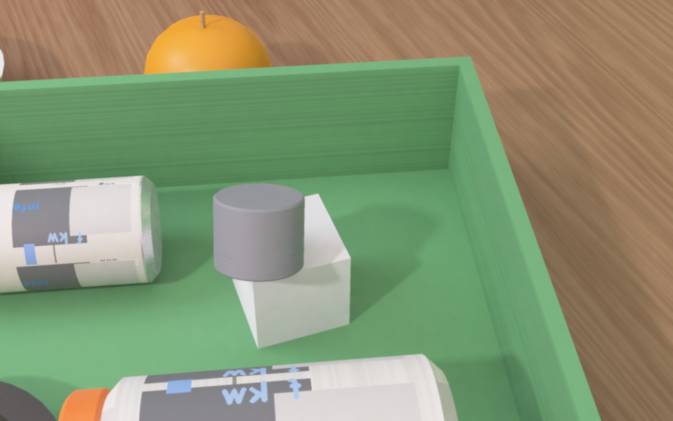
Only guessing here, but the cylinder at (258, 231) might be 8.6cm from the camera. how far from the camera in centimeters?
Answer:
39.7 cm
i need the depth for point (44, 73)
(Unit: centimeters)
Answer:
62.6 cm
